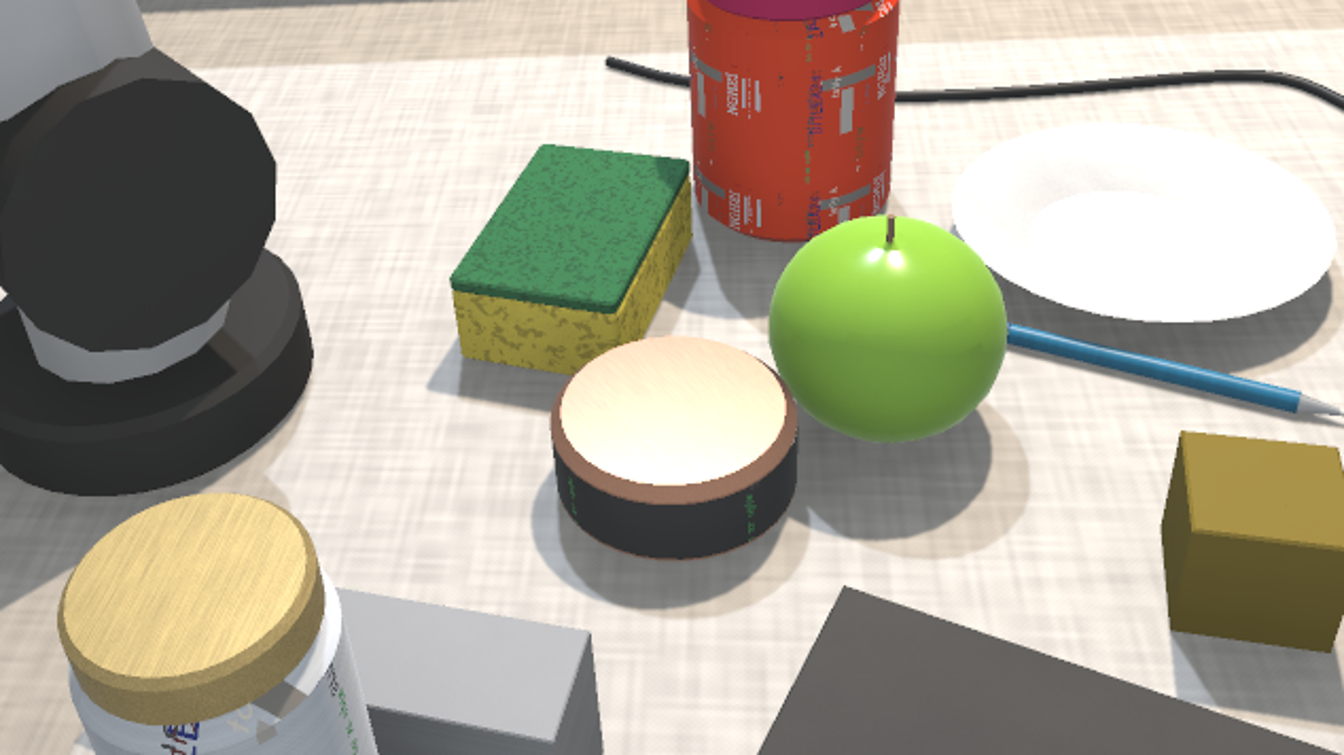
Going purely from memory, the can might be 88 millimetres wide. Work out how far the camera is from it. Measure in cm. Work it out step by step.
True size ≈ 8.0 cm
Opposite edges: (554, 449), (796, 449)
Apparent size = 796 − 554 = 242 px
Focal length ≈ 1450 px
Distance from the camera = focal length × true size / apparent size = 1450 × 8.0 / 242 = 47.9 cm
